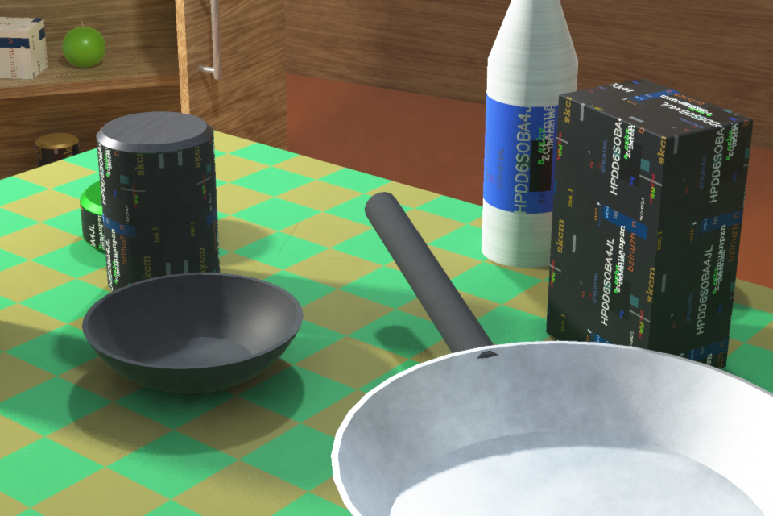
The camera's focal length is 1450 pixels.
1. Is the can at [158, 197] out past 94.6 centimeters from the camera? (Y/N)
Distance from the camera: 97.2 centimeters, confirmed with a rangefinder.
Y
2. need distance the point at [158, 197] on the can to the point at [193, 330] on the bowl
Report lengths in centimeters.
9.3 centimeters
